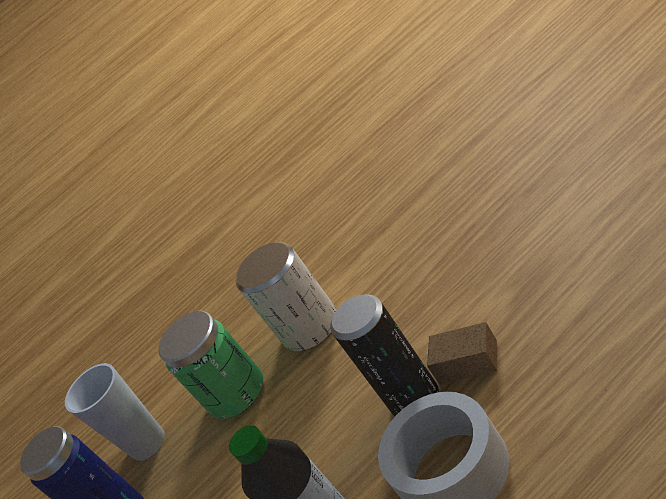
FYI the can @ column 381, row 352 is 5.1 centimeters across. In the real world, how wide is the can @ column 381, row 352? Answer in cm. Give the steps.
True span ≈ 5.1 cm, as given
No estimate is needed, so the answer is 5.1 cm.
